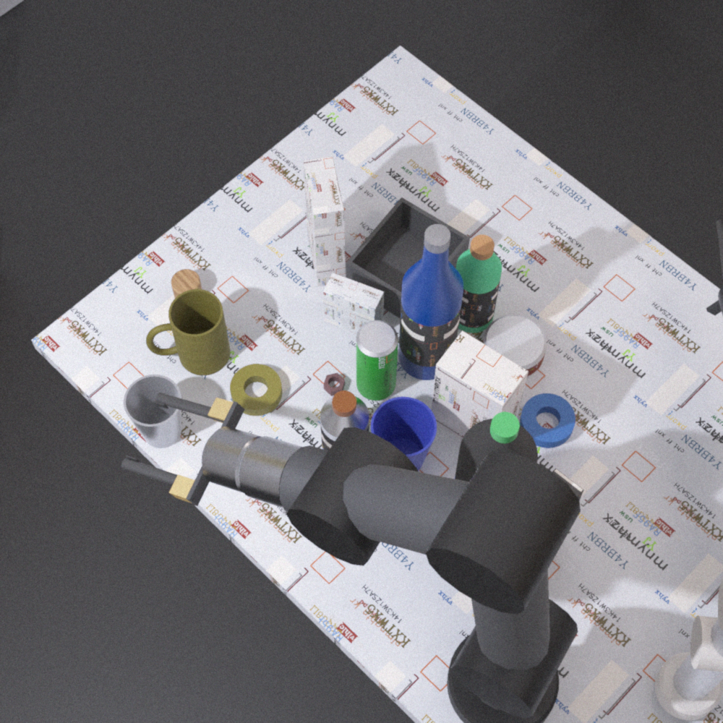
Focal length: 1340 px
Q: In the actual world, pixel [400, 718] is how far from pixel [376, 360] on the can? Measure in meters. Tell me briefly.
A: Roughly 0.9m in a straight line.
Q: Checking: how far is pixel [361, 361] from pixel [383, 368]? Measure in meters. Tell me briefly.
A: It comes to 0.03m.
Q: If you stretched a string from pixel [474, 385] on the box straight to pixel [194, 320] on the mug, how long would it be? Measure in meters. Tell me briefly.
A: Roughly 0.42m in a straight line.
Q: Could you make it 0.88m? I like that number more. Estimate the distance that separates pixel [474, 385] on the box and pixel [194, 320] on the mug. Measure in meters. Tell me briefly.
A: 0.42m
